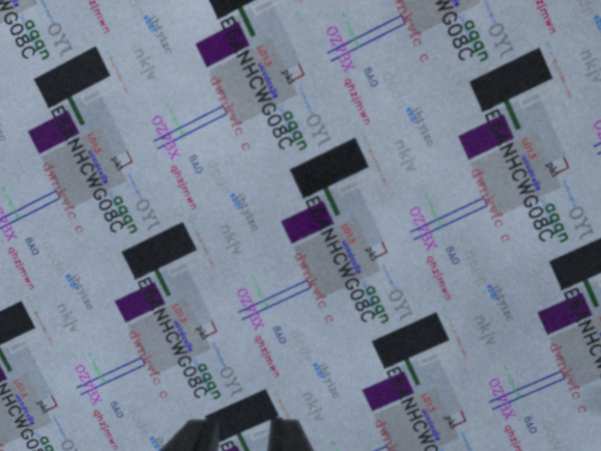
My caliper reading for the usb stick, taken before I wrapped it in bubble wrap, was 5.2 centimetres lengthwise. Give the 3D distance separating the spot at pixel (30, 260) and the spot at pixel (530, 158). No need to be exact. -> 13 centimetres
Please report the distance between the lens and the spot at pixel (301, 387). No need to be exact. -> 13 centimetres
